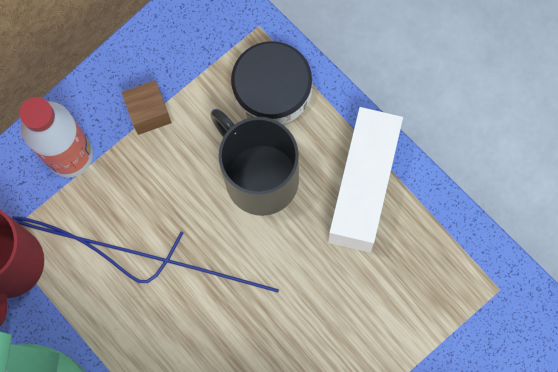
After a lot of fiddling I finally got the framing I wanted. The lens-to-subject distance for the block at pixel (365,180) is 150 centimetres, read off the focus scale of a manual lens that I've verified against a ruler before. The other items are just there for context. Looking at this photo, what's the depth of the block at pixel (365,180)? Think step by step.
Depth = 150.0 cm (given)
There's nothing to calculate: the depth is 150.0 cm.
